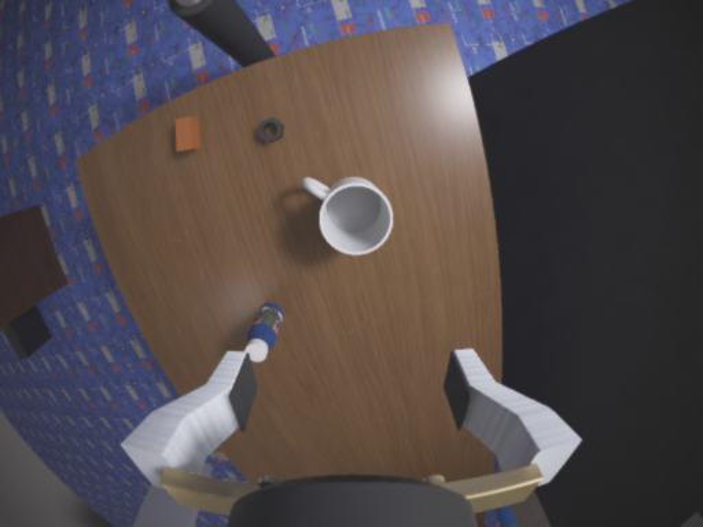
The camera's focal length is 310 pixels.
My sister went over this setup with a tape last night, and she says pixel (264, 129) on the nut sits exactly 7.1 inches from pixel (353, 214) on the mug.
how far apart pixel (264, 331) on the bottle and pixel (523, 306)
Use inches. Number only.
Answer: 36.8
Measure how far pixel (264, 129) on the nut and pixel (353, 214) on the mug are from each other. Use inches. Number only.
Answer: 7.1
